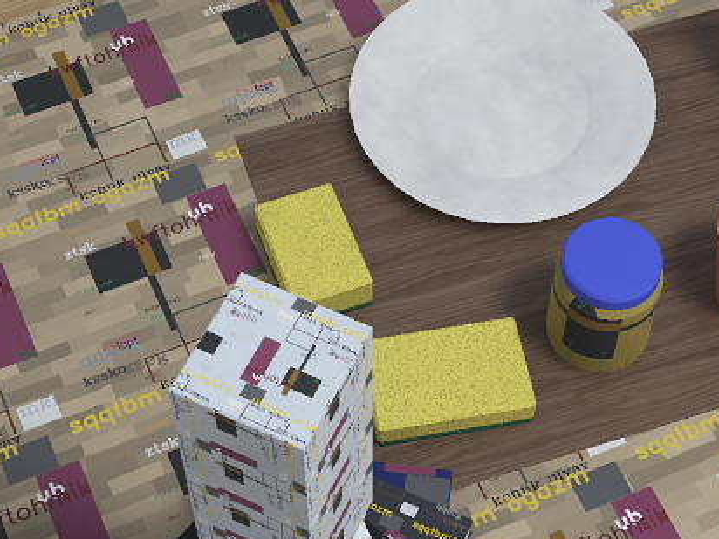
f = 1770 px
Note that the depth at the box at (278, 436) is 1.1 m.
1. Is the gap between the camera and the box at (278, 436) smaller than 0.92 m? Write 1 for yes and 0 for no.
0
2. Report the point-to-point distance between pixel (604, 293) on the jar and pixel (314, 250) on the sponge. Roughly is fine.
It comes to 0.3 m.
